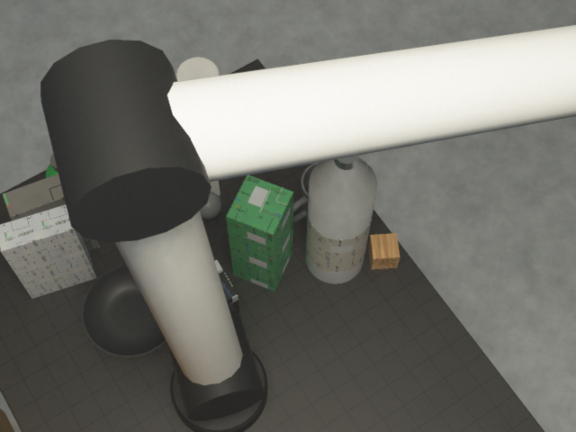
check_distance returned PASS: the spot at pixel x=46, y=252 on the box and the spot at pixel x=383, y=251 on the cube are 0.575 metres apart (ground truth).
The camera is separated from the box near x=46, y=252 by 1.52 metres.
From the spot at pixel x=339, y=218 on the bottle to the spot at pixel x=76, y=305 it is 0.523 metres.
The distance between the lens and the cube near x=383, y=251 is 1.64 metres.
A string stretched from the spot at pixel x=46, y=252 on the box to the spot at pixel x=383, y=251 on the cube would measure 0.575 metres.
